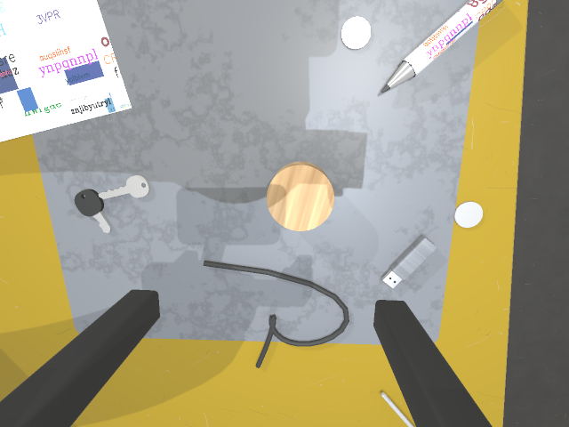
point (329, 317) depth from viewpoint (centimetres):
28
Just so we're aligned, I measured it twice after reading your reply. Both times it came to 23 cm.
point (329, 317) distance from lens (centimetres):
23
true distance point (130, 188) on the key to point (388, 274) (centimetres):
19
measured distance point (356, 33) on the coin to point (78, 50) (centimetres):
17
